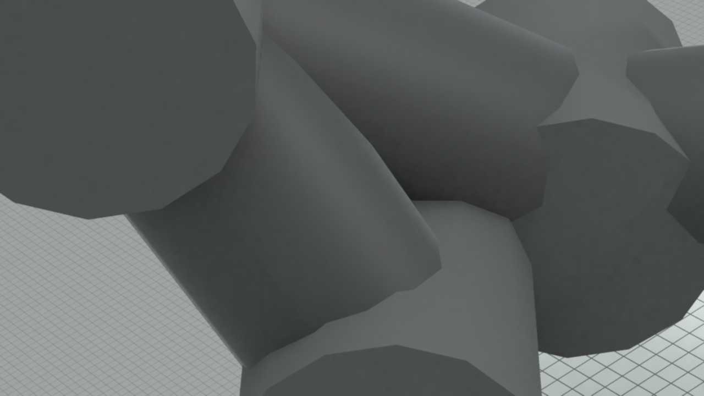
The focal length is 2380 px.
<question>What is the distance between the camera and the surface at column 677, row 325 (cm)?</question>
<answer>roughly 102 cm</answer>
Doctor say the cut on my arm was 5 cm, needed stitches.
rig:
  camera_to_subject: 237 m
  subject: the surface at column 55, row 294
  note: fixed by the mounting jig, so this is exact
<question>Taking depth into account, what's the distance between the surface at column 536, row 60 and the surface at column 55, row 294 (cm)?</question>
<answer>roughly 157 cm</answer>
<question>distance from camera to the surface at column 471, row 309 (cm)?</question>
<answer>roughly 79 cm</answer>
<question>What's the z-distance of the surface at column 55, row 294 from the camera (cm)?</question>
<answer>It looks closer to 237 cm, so I'd double-check that 237 m.</answer>
